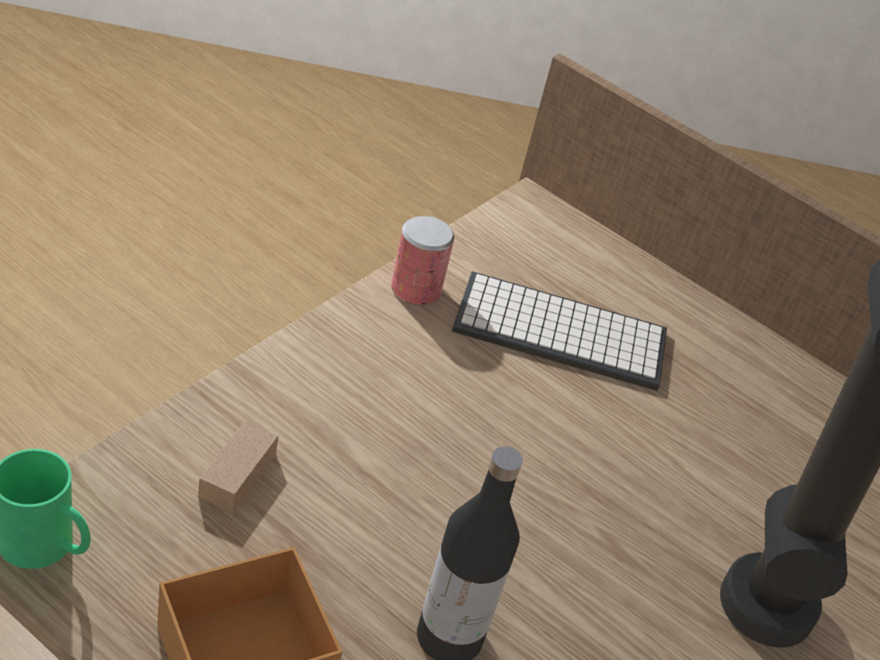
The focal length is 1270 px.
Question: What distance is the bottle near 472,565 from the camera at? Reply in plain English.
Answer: Somewhere near 1.27m.

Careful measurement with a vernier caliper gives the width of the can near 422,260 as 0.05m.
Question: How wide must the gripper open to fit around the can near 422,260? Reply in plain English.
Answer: According to the information above, 0.05m.

